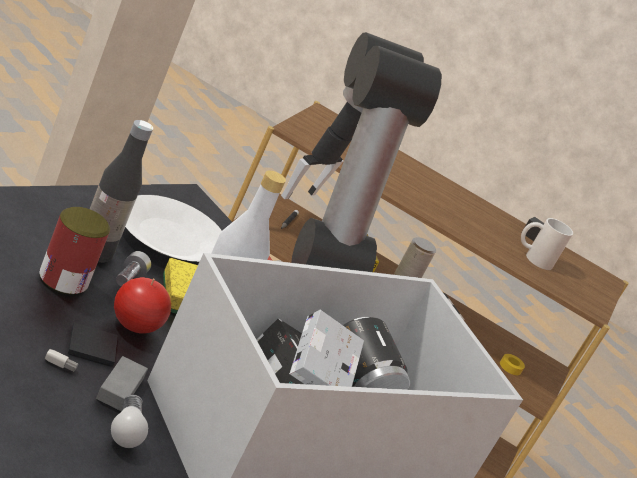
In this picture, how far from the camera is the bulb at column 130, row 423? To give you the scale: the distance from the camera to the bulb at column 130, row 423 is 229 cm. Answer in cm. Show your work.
Distance from the camera ≈ 229.0 cm (from the question)
So the depth is 229.0 cm.
